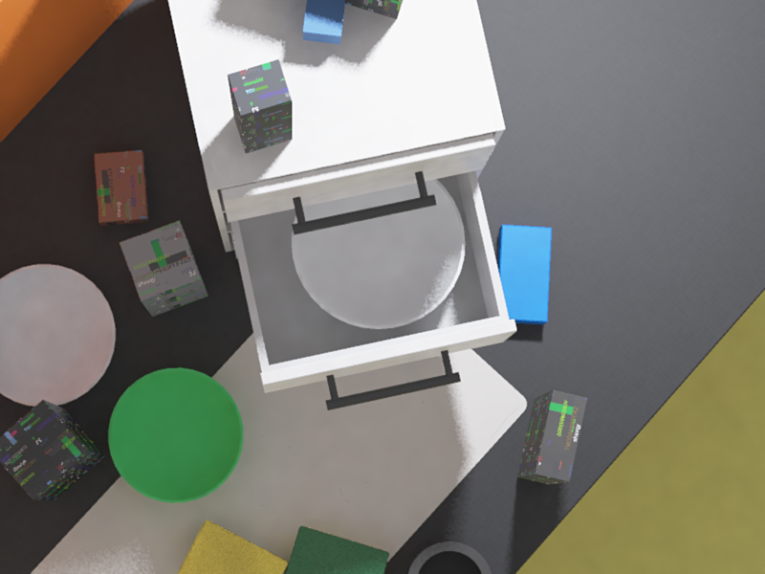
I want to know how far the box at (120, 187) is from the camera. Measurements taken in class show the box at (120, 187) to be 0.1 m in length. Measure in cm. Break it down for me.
Real span ≈ 10.0 cm (given)
Opposite edges: (118, 152), (124, 223)
Span in the image = √((124 − 118)² + (223 − 152)²) = 71 px
Focal length ≈ 2150 px
Distance from the camera = focal length × real span / span in the image = 2150 × 10.0 / 71 = 302.8 cm
